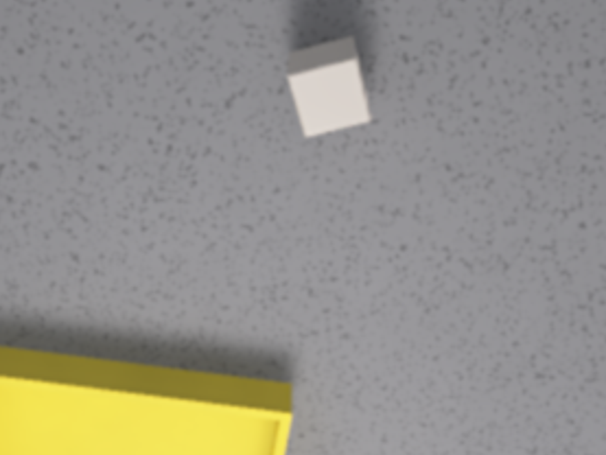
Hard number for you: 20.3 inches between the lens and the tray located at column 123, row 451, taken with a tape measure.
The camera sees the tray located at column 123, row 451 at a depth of 20.3 inches.
